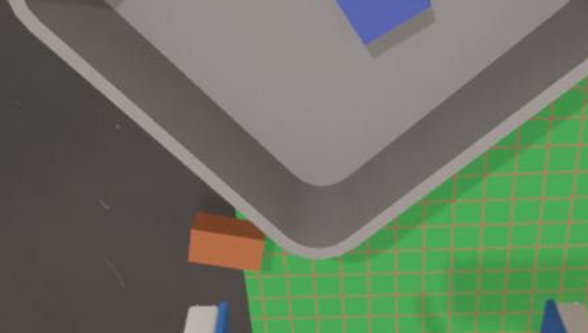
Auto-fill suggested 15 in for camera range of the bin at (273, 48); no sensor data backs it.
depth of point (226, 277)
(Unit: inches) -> 16 in
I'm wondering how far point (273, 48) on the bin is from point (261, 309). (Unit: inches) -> 6 in
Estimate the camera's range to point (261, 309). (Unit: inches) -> 16 in
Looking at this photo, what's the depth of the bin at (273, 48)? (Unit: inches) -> 13 in
